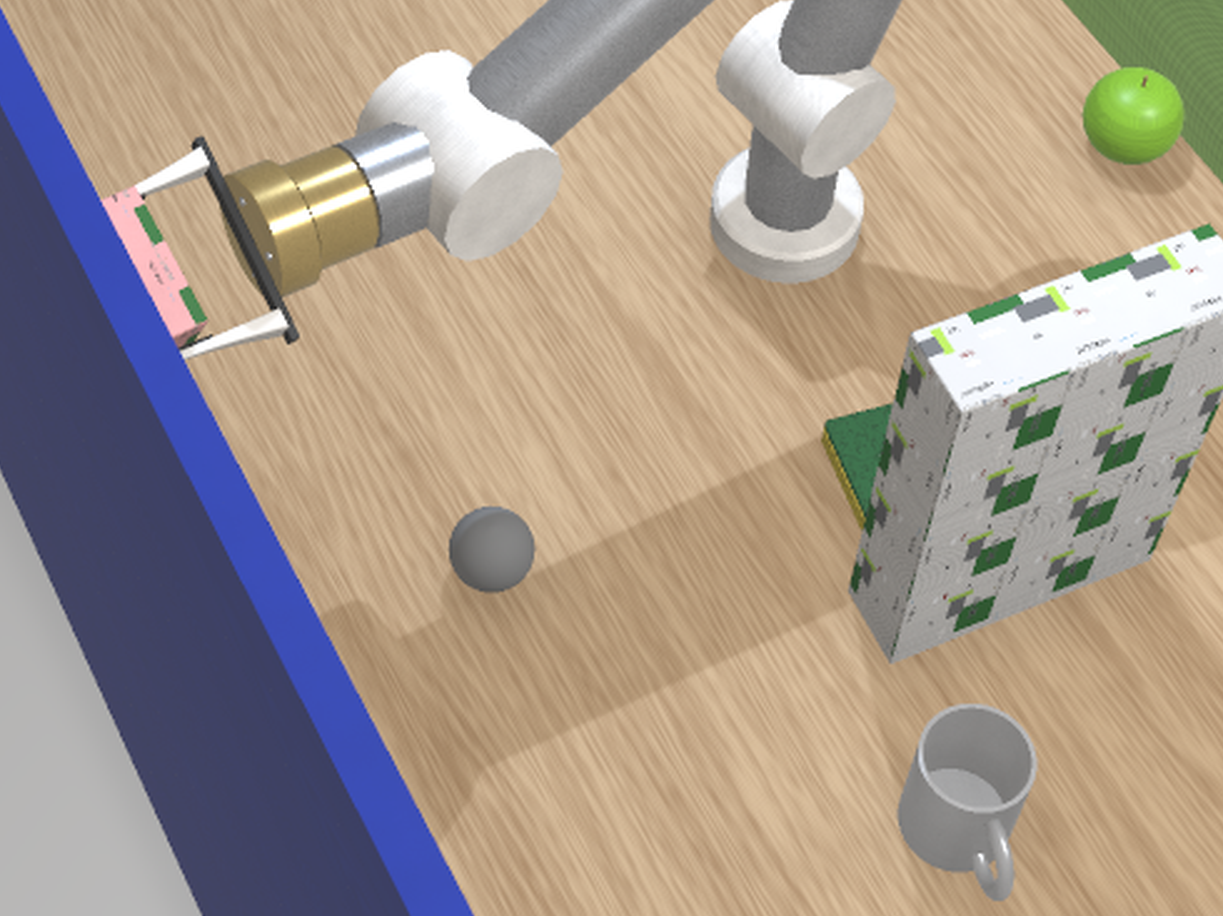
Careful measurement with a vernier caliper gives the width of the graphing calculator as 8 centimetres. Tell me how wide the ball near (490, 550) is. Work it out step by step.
Depth ≈ 151.9 cm
Opposite edges: (450, 550), (532, 550)
Span in the image = 532 − 450 = 82 px
Focal length ≈ 2350 px
Physical span = depth × span in the image ÷ focal length = 151.9 × 82 ÷ 2350 = 5.3 cm
